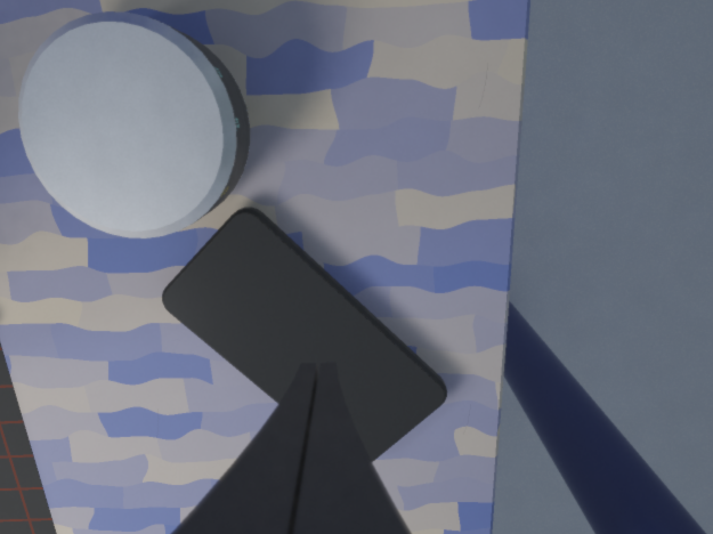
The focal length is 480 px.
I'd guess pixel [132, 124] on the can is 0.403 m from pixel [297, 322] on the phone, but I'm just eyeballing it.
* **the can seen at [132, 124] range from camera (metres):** 0.176
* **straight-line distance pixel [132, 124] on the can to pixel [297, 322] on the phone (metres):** 0.112
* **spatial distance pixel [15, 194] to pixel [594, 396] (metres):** 1.138
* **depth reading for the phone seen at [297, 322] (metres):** 0.23
